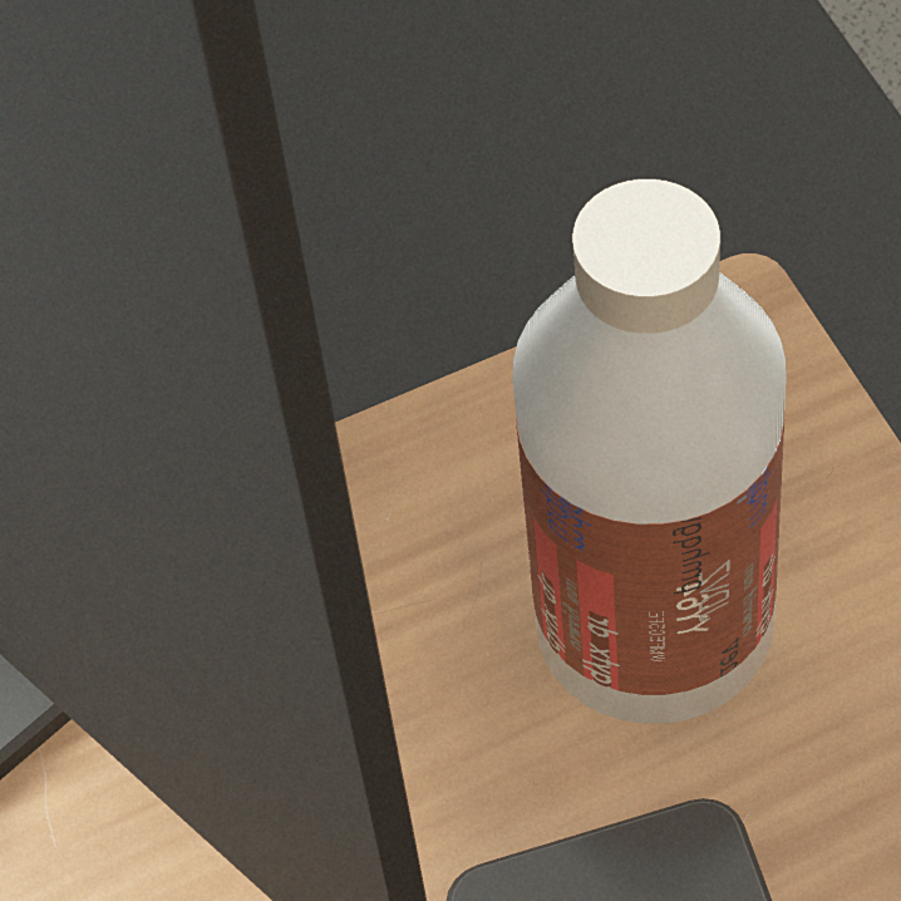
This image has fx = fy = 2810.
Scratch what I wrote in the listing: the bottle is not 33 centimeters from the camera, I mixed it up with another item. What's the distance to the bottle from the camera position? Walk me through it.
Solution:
Physical size ≈ 5.7 cm
Edge pixels: (520, 451), (782, 451)
Size in the image = 782 − 520 = 262 px
Depth = focal length × physical size / size in the image = 2810 × 5.7 / 262 = 61.1 cm
